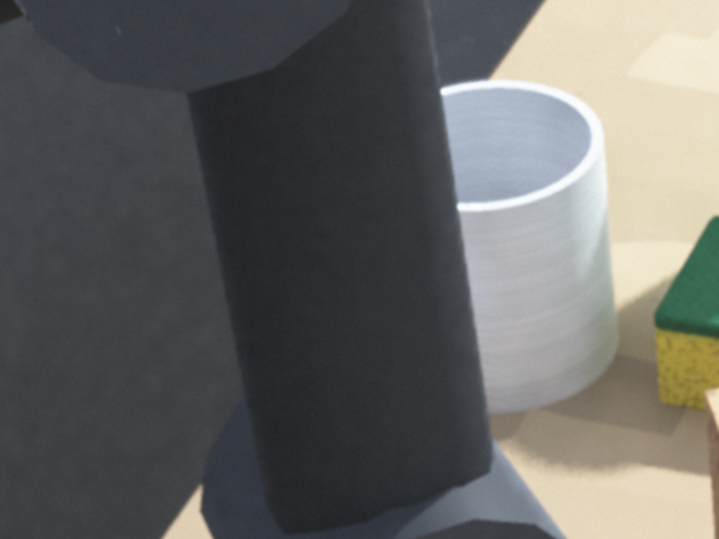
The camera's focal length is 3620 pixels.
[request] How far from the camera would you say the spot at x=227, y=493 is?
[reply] Around 35.4 in.
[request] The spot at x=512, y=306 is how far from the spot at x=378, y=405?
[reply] Around 13.7 in.
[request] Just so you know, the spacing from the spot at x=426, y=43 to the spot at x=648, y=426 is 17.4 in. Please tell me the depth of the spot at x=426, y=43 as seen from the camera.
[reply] Around 34.2 in.
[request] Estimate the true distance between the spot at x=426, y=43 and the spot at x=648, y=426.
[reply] 17.4 in.
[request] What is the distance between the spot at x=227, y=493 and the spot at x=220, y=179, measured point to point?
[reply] Around 4.9 in.
